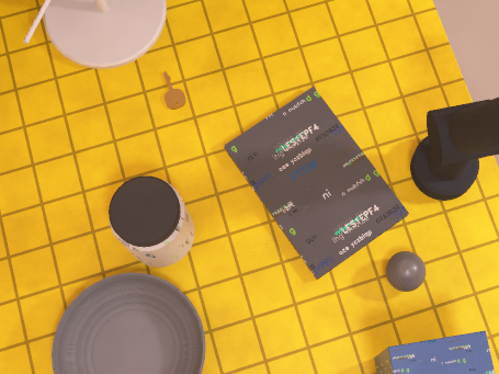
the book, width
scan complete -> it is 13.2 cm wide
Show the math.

Physical span = 13.2 cm (given)
Answer: 13.2 cm
